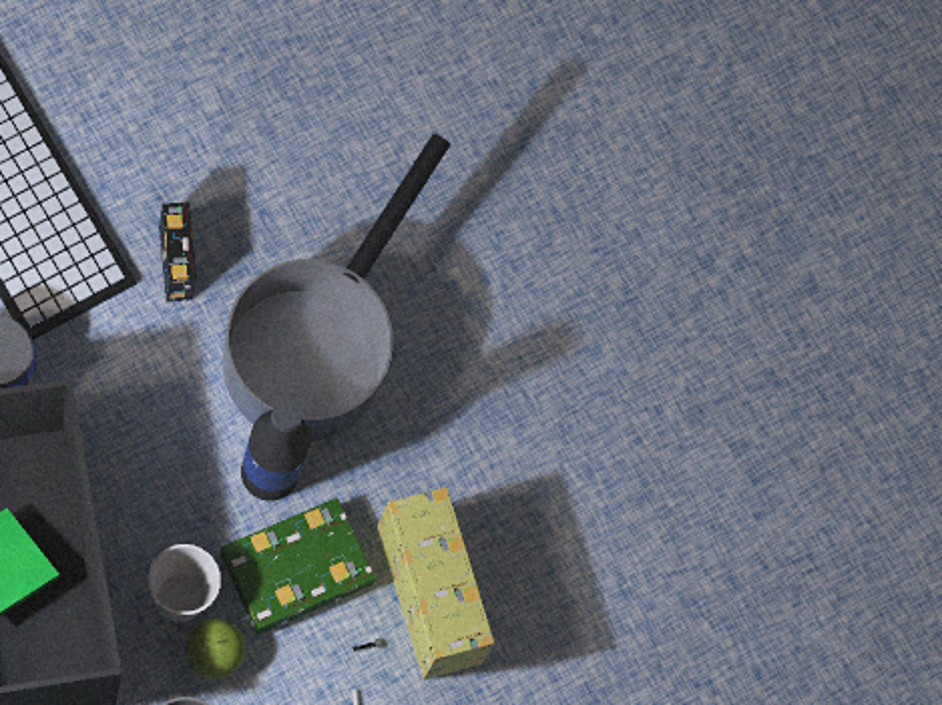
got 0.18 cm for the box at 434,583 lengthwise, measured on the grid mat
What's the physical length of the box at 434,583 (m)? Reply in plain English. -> I think there's been a mix-up: it looks like 0.18 m, not 0.18 cm.
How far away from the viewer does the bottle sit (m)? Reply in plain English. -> The bottle sits about 3.87 m away.
